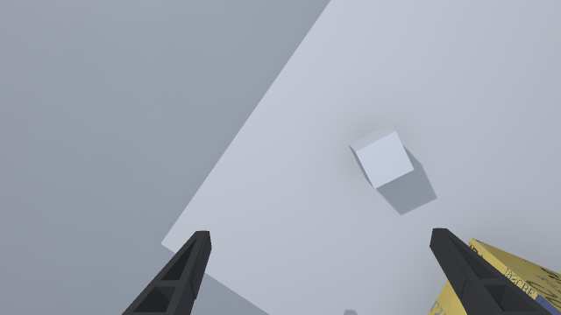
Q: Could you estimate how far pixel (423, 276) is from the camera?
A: 223 millimetres
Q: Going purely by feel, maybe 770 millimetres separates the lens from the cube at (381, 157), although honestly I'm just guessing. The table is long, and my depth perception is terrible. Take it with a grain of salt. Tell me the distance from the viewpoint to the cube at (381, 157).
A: 184 millimetres
